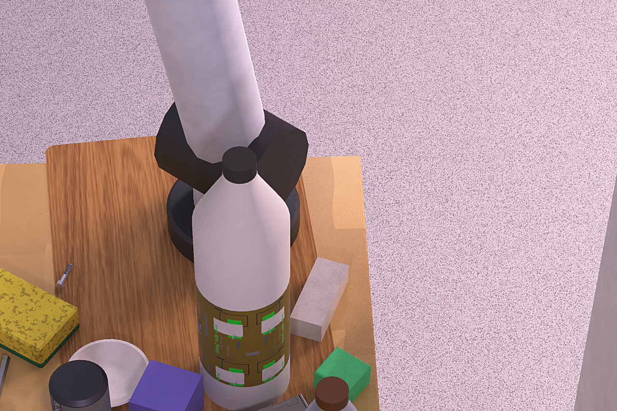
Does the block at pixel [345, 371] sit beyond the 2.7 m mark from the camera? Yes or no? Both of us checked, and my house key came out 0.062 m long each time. No.
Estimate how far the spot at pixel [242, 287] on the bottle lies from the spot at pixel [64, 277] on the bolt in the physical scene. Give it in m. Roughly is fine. Roughly 0.3 m.
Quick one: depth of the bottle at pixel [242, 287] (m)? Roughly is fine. Roughly 1.8 m.
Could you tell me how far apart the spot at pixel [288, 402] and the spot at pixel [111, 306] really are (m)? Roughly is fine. Roughly 0.2 m.
